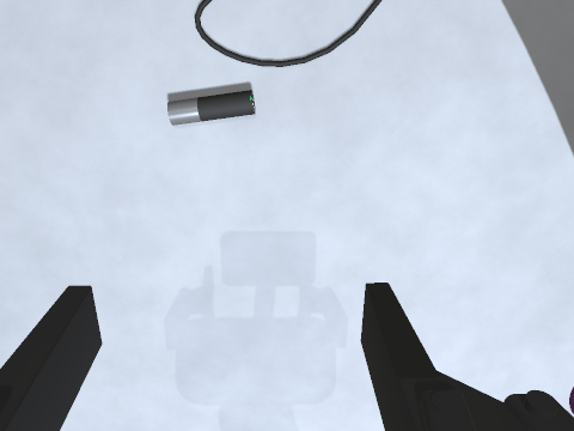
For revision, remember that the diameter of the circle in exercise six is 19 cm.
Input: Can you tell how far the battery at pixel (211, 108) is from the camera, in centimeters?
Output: Approx. 35.8 cm.
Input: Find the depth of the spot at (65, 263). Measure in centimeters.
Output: Approx. 42.8 cm.
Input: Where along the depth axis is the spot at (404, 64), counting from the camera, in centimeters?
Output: Approx. 36.7 cm.
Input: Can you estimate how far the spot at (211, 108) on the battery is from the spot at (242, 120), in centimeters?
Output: Approx. 3.1 cm.
